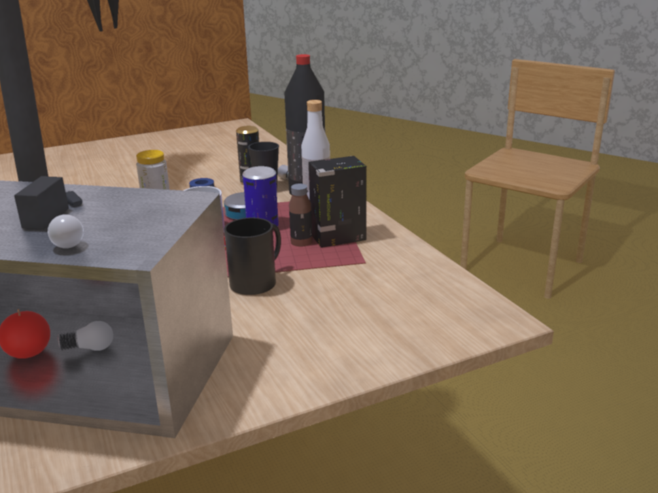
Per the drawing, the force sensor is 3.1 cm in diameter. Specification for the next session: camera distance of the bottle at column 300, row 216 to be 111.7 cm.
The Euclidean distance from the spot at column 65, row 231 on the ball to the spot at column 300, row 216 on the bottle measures 58.4 cm.
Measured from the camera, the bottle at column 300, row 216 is 134.3 cm away.
